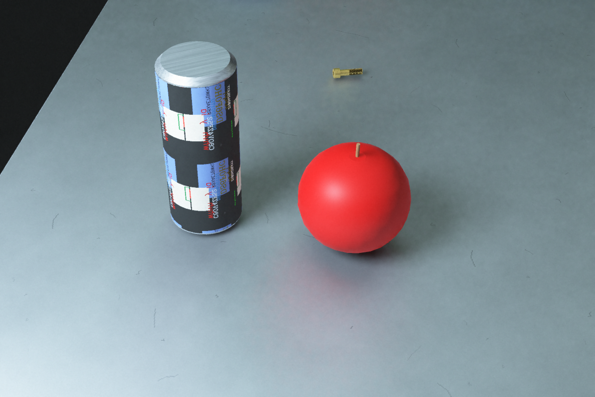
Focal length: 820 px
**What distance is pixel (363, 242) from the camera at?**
55 cm

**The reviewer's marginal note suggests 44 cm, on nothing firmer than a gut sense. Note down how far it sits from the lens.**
55 cm

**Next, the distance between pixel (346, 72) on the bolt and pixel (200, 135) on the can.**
26 cm

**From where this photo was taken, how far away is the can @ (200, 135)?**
54 cm

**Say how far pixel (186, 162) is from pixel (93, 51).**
29 cm

